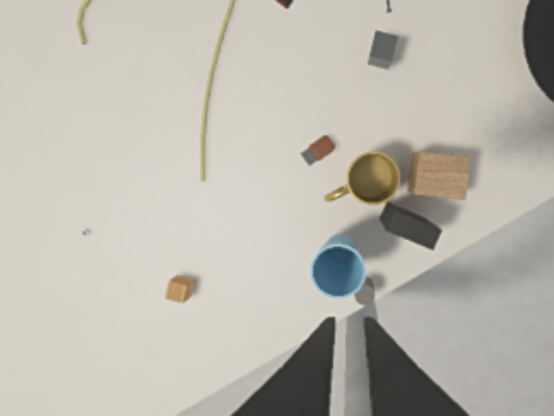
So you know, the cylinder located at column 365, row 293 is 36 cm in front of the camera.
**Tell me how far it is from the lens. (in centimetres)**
36

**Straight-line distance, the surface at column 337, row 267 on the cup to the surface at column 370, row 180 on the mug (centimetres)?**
9.7

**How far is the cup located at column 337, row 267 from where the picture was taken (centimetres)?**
37.5

